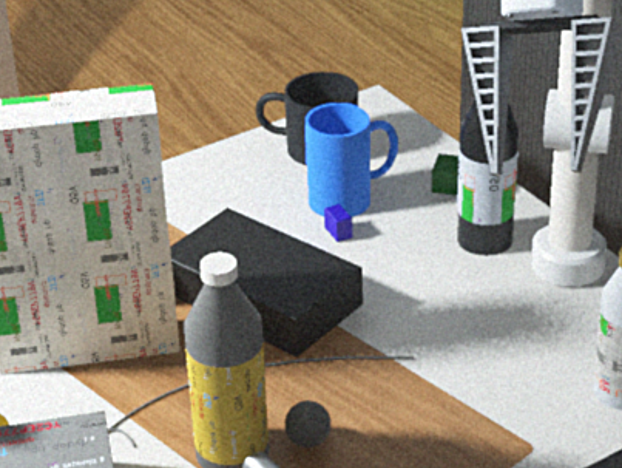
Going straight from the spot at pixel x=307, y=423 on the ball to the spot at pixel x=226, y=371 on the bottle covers 0.4 feet.
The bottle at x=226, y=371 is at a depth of 4.6 feet.
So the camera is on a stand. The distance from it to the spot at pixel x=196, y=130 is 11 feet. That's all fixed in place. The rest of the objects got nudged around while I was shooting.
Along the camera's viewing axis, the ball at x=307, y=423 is 4.8 feet out.
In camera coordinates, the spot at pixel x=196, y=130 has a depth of 11 feet.
